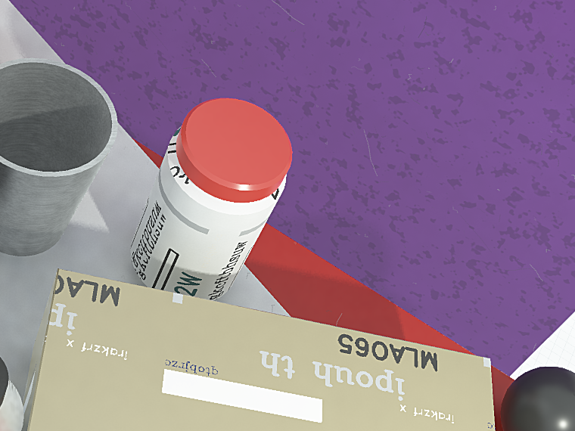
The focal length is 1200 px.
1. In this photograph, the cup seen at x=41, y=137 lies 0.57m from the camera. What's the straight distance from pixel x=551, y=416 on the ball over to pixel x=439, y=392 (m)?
Straight line: 0.076 metres.
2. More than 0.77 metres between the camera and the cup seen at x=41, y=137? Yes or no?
No.
